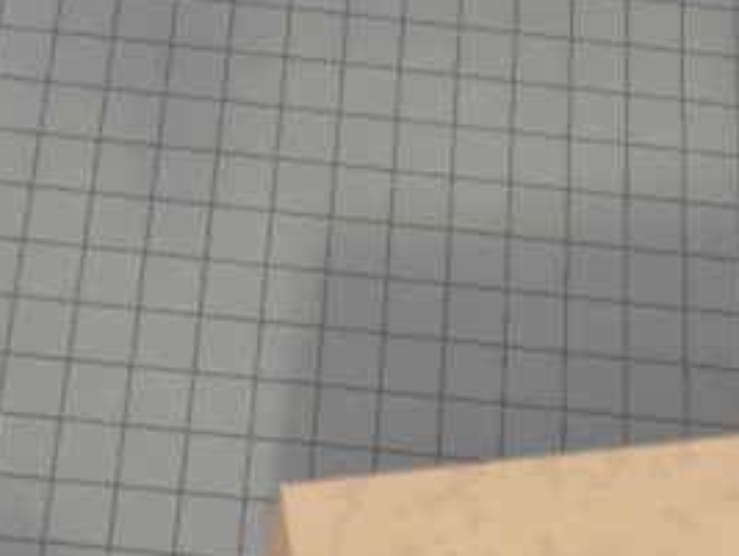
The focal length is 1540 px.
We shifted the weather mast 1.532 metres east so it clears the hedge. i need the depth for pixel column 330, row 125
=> 0.266 metres
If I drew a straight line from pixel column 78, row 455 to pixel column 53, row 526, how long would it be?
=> 0.012 metres
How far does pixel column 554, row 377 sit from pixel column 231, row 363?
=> 0.053 metres
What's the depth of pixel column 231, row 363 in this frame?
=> 0.246 metres
